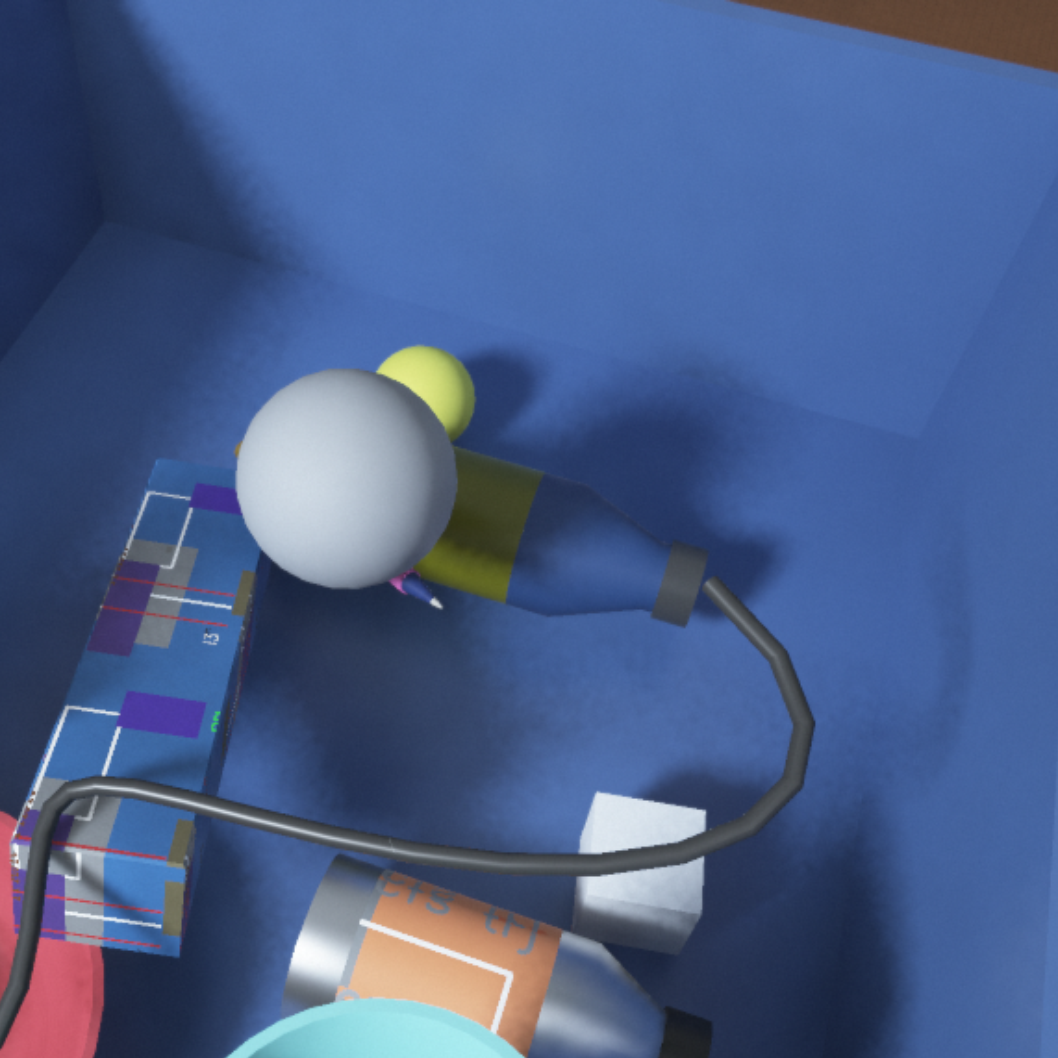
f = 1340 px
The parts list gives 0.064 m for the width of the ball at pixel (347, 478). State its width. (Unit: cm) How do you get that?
Physical size ≈ 6.4 cm (your figure)
There's nothing to calculate: the width is 6.4 cm.
